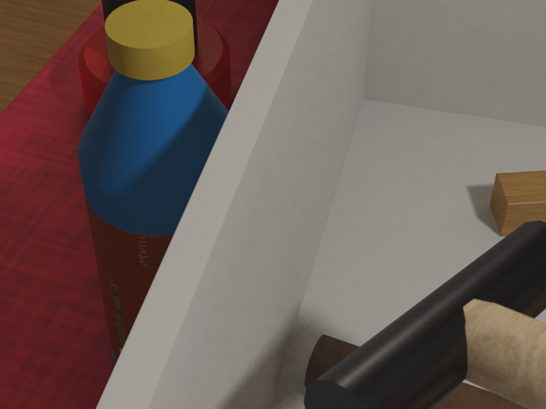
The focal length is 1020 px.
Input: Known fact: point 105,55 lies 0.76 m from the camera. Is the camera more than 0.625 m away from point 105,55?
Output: Yes
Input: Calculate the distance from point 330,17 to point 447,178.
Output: 0.21 m
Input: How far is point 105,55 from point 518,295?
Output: 0.435 m
